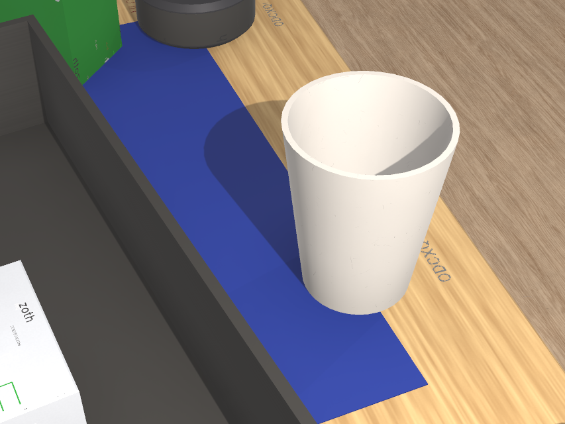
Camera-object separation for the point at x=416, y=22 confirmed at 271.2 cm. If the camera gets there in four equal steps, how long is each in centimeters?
67.8
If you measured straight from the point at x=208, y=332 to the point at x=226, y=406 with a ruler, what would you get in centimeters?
5.1
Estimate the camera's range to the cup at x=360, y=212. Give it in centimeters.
53.7
